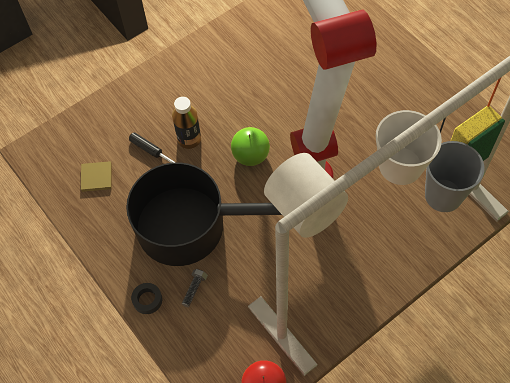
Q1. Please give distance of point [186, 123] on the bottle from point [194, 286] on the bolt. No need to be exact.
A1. 31 cm

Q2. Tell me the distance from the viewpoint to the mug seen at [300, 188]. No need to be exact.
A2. 101 cm

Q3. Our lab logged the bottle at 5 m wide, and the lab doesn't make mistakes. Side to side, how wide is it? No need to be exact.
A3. About 5 cm, going by the photo. Is 5 m a typo?

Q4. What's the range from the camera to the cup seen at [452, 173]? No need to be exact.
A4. 121 cm

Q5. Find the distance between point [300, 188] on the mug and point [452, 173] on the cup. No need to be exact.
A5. 31 cm

